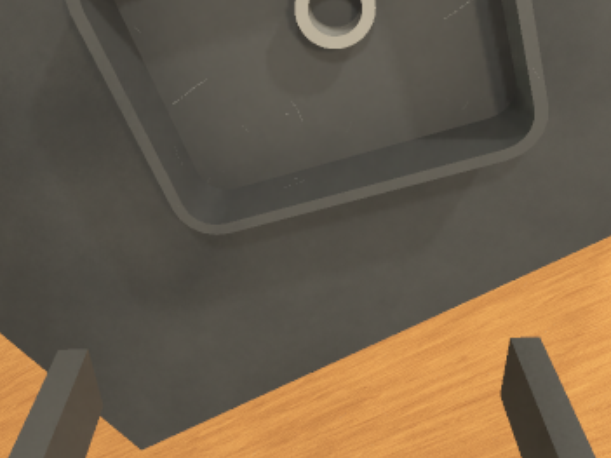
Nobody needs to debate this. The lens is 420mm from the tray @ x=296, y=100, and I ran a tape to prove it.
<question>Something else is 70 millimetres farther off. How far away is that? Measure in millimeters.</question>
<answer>490 millimetres</answer>
